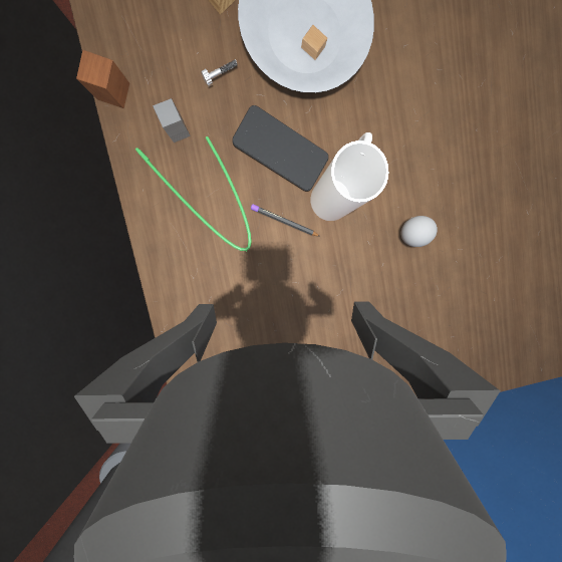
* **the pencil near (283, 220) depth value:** 14.2 in
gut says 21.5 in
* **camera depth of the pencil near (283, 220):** 14.2 in
